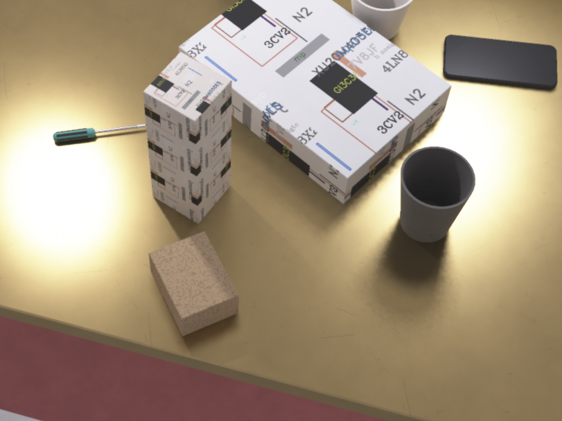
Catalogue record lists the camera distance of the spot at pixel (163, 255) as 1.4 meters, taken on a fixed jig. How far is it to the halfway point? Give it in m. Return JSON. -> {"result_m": 0.7}
